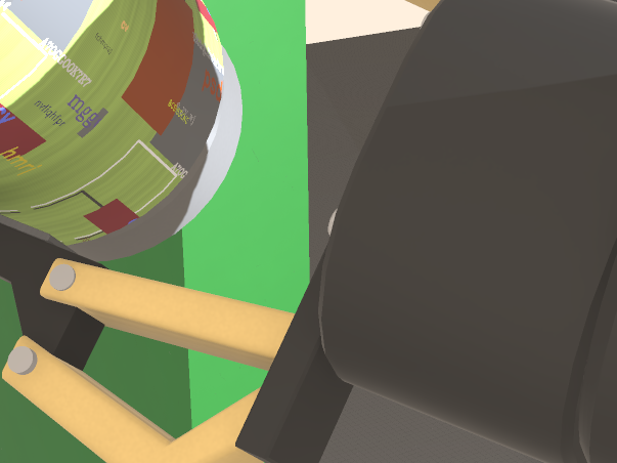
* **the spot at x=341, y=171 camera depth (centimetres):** 393
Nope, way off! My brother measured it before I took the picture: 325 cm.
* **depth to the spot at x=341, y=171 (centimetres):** 325
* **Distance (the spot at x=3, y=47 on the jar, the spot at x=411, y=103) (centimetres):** 5
